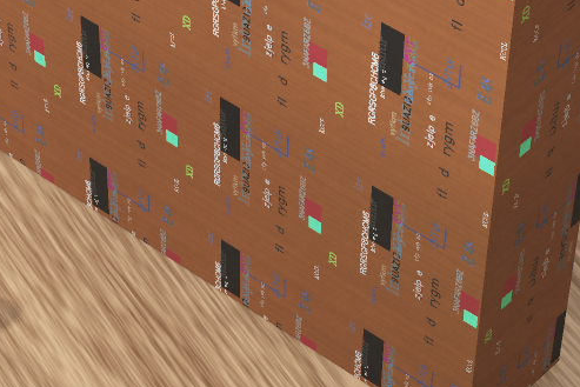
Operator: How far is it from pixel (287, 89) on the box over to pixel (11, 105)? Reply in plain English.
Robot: Between pixel (287, 89) on the box and pixel (11, 105), the distance is 16 cm.
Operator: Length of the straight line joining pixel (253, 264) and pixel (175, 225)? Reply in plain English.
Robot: As the crow flies, pixel (253, 264) to pixel (175, 225) is 3.8 cm.
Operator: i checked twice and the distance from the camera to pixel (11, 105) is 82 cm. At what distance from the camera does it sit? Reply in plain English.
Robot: The camera depth at pixel (11, 105) is 82 cm.
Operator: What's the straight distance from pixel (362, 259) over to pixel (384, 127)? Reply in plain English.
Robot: The Euclidean distance from pixel (362, 259) to pixel (384, 127) measures 6.1 cm.
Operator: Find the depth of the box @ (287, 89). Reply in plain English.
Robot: Seen from the camera, the box @ (287, 89) lies at a depth of 69.8 cm.
